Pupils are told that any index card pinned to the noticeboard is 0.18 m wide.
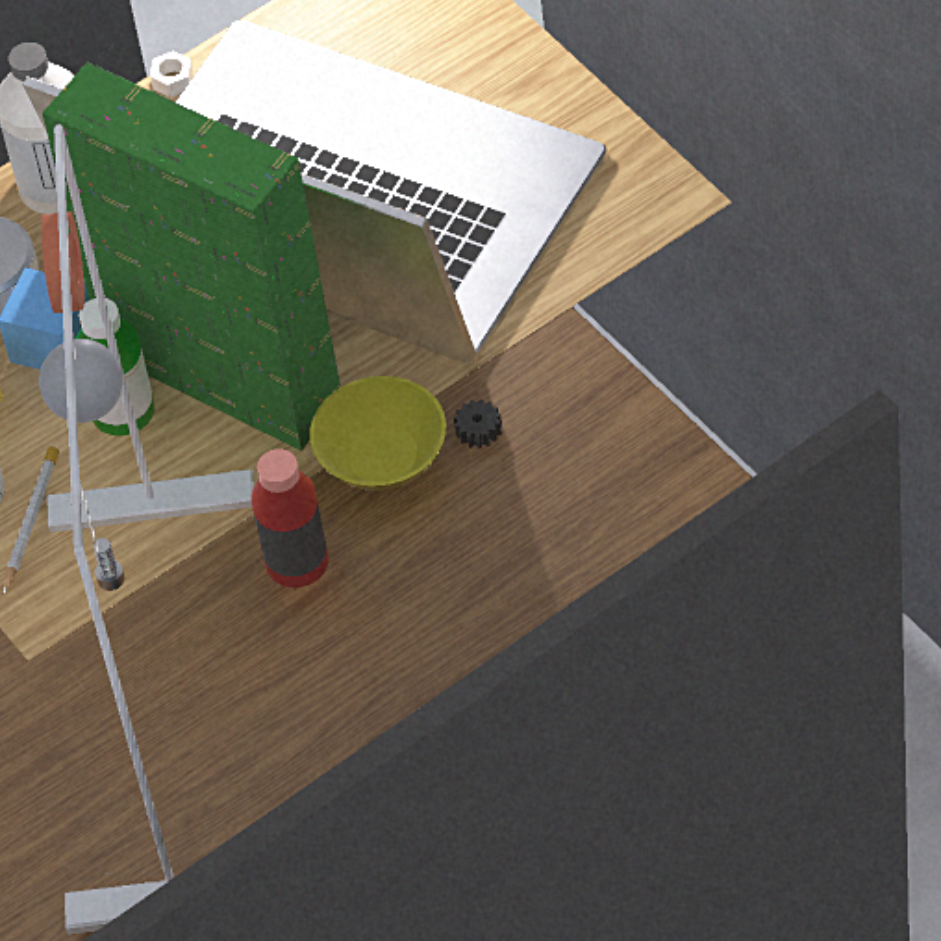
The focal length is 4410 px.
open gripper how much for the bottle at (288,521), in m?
Somewhere near 0.05 m.
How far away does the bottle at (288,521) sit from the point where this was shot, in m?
Roughly 3.27 m.
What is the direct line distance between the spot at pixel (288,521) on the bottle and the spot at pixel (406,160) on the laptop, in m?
Around 0.42 m.
